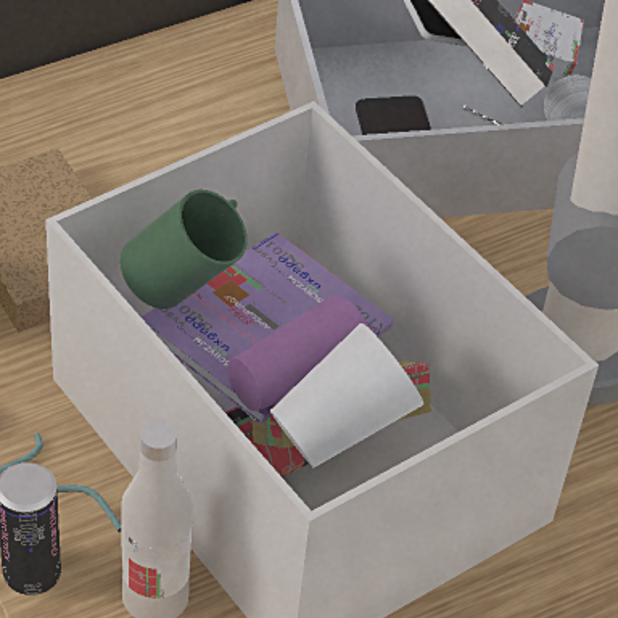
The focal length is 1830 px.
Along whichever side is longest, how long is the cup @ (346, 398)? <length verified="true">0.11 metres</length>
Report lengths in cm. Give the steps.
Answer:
True size = 11.0 cm (from the question)
There's nothing to calculate: the length is 11.0 cm.
